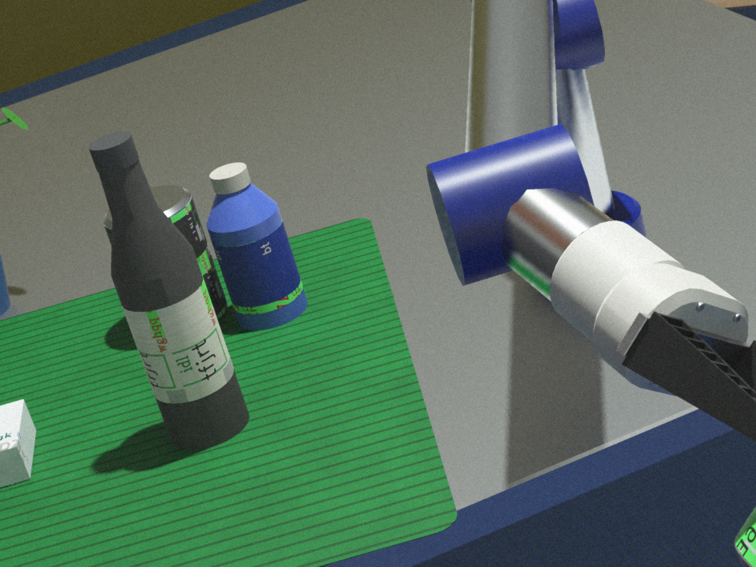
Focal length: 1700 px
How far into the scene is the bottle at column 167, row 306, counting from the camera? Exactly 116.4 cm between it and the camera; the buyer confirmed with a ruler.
116.4 cm
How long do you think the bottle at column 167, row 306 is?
approximately 23.6 cm
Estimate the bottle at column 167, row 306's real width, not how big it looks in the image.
approximately 5.9 cm
